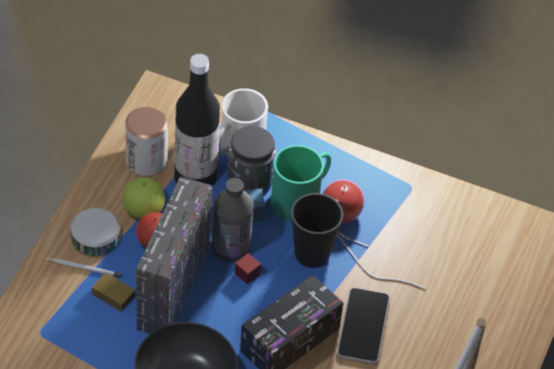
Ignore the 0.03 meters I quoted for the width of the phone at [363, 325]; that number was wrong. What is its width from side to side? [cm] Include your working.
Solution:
Distance from the camera: about 315.9 cm
Endpoints: (343, 322), (383, 329)
Apparent size = sqrt((383 - 343)^2 + (329 - 322)^2) = 41 px
Focal length: about 1880 px
Physical size = distance from the camera * apparent size / focal length = 315.9 * 41 / 1880 = 6.9 cm
